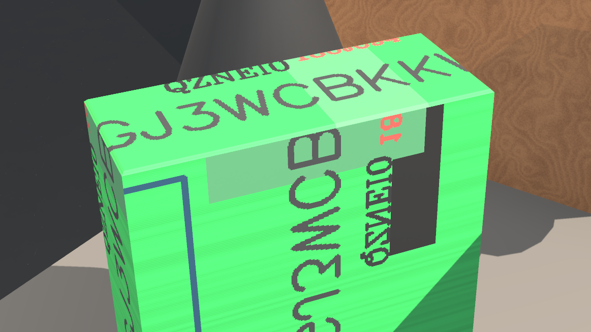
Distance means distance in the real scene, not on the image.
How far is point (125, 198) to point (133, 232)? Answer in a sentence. The distance is about 0.9 cm.
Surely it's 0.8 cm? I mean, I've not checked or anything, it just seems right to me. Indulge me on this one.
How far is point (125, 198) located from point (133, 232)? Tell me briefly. Looks like 0.9 cm.
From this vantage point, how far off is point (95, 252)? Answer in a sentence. The depth is 49.3 cm.
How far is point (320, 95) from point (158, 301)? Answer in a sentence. It's about 6.2 cm.
